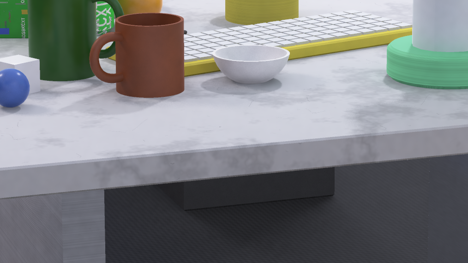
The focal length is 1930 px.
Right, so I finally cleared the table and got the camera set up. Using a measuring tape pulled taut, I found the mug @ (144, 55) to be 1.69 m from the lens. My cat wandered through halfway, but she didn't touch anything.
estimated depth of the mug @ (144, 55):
1.69 m
